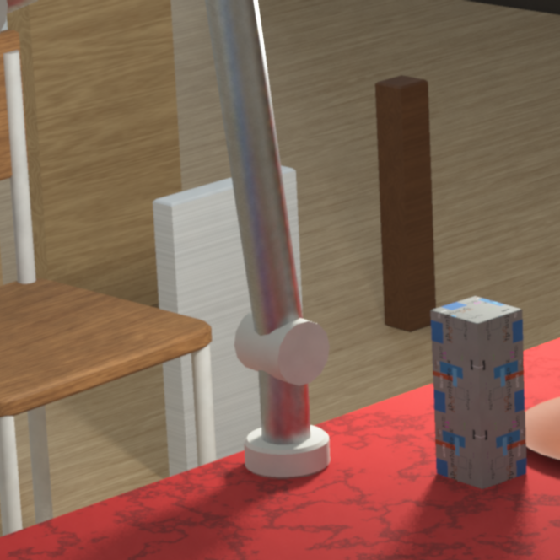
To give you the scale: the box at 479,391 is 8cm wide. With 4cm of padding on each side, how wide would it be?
16cm

